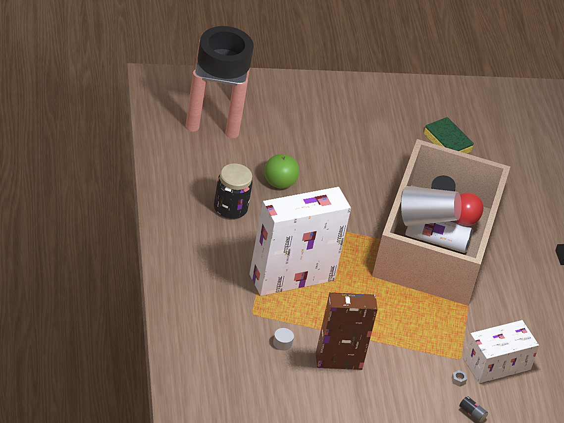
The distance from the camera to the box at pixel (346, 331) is 12 ft.
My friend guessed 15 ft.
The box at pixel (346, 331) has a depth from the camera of 12 ft.
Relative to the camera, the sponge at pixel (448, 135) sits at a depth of 14 ft.
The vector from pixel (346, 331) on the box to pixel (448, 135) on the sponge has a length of 2 ft.
